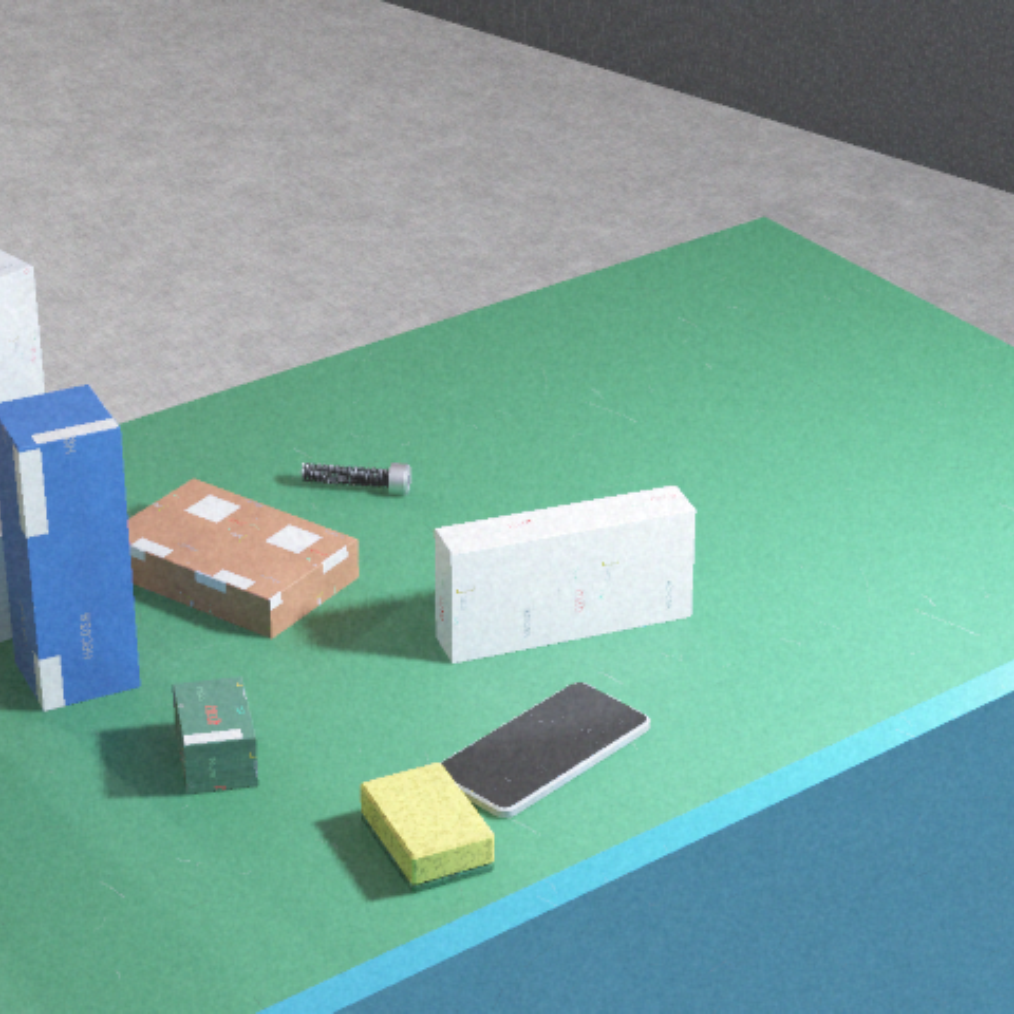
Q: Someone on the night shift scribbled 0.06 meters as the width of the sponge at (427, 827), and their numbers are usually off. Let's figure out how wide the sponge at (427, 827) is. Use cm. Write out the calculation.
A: Depth ≈ 180.5 cm
Endpoints: (386, 855), (466, 800)
Size in the image = sqrt((466 - 386)^2 + (855 - 800)^2) = 97 px
Focal length ≈ 2830 px
Physical size = depth * size in the image / focal length = 180.5 * 97 / 2830 = 6.2 cm
